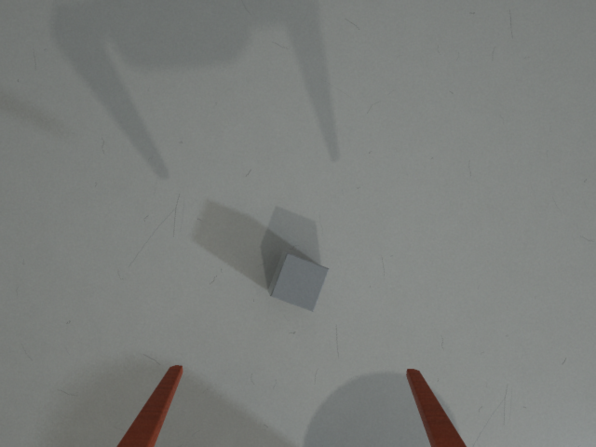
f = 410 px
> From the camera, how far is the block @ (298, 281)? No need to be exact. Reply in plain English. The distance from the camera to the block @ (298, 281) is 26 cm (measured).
It's 26 cm away.
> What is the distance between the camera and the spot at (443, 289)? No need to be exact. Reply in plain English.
The depth is 30 cm.
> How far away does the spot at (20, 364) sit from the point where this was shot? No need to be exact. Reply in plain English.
26 cm.
